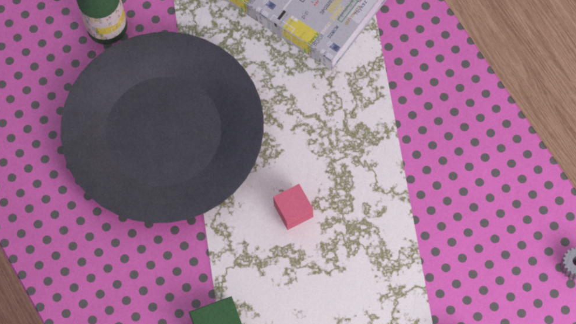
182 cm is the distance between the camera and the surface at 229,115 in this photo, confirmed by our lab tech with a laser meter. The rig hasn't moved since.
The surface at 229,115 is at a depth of 182 cm.
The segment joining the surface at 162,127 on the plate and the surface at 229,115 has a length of 8 cm.
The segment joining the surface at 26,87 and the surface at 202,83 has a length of 20 cm.
